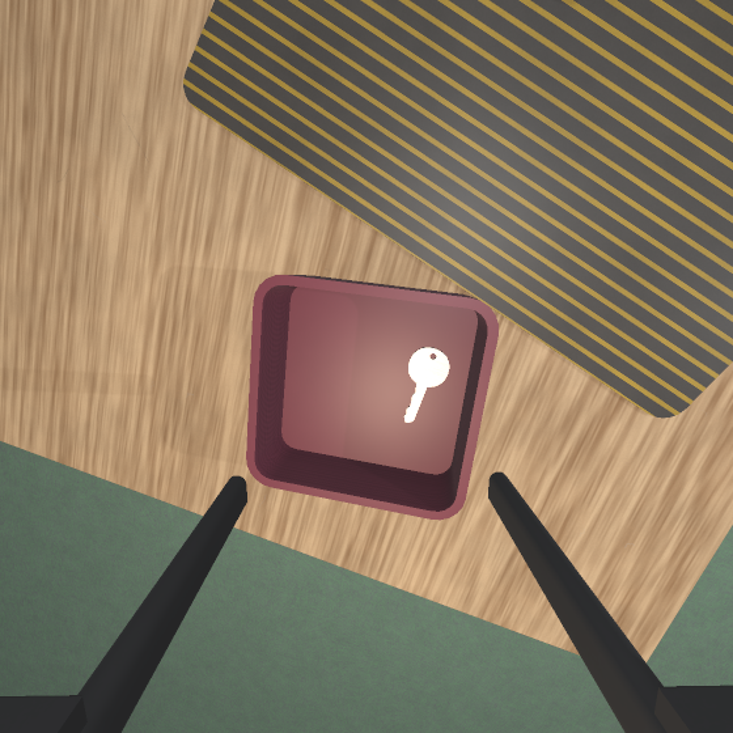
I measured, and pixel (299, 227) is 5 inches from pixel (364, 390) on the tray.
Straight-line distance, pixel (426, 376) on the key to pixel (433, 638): 62 inches.
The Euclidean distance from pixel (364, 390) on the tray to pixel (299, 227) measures 5 inches.
